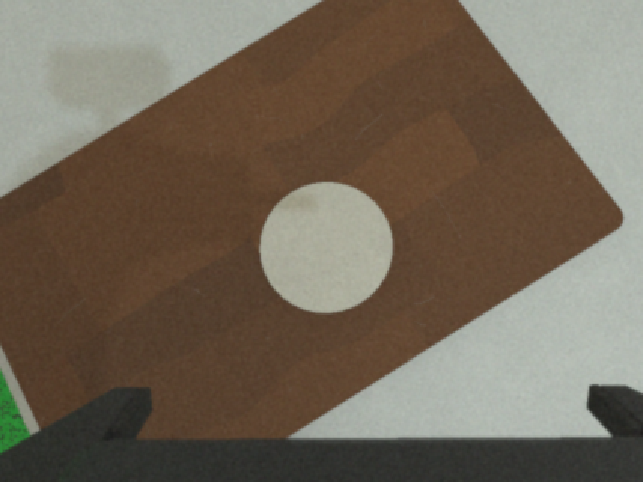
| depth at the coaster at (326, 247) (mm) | 381 |
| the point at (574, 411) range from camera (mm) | 349 |
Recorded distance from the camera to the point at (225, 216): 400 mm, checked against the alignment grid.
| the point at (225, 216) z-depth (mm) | 400 |
